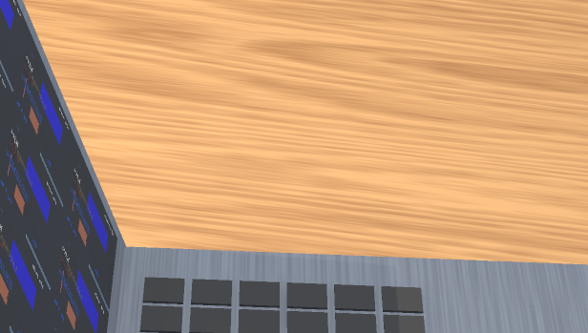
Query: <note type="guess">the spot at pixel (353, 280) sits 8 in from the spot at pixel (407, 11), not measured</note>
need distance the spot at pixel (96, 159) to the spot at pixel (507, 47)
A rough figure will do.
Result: ~9 in
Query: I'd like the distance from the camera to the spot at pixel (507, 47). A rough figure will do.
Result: ~42 in
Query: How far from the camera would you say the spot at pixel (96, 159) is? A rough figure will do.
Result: ~37 in
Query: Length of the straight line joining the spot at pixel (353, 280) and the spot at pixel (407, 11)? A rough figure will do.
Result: ~10 in
